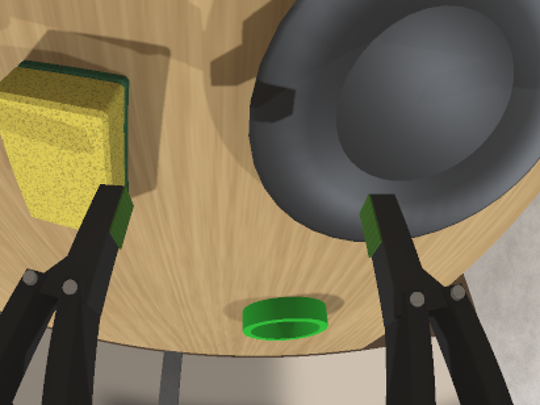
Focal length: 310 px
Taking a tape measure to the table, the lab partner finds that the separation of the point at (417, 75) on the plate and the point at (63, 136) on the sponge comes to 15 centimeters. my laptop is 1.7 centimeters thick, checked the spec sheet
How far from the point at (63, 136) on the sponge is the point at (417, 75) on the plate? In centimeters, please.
15
